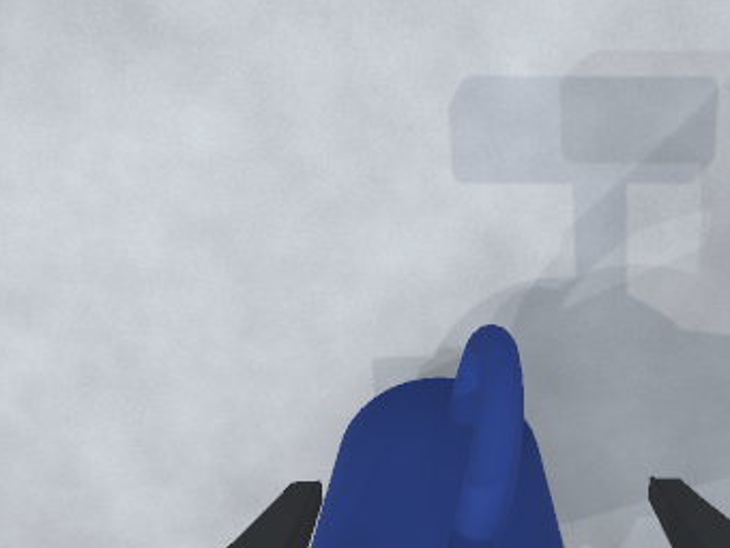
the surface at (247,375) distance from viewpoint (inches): 8.8
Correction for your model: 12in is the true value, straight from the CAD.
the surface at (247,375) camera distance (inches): 12
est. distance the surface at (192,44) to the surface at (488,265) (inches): 5.6
